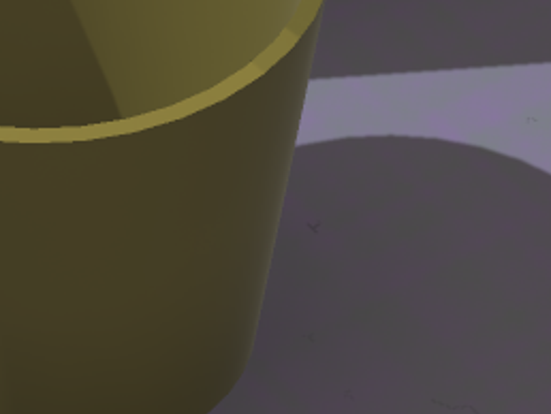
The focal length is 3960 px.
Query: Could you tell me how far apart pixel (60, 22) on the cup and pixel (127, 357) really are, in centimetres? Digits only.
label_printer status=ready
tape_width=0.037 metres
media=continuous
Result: 6.4
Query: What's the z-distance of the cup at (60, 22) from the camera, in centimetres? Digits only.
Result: 62.7
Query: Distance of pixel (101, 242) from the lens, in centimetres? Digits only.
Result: 56.7
